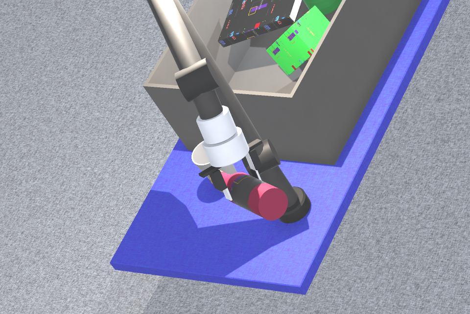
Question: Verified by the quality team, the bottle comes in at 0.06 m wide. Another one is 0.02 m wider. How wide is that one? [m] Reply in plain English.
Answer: Going by the figure you gave, it's 0.08 m.

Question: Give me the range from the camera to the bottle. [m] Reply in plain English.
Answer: The range from the camera to the bottle is 3.5 m.

